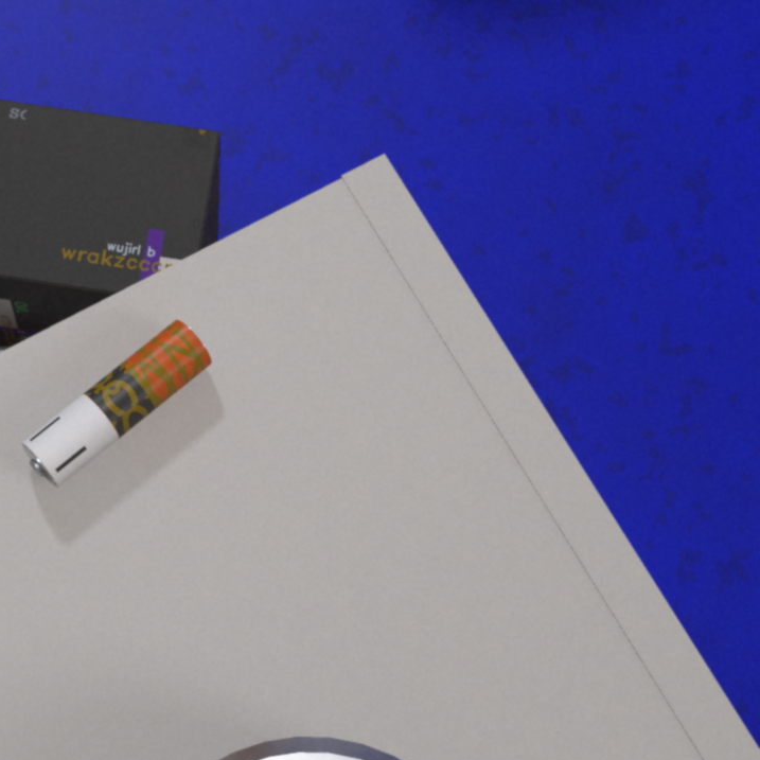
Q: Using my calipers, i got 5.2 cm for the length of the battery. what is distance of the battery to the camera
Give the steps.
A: Actual size ≈ 5.2 cm (as stated)
Opposite edges: (34, 469), (199, 338)
Apparent size = √((199 − 34)² + (469 − 338)²) = 211 px
Focal length ≈ 1860 px
Distance from the camera = focal length × actual size / apparent size = 1860 × 5.2 / 211 = 45.8 cm
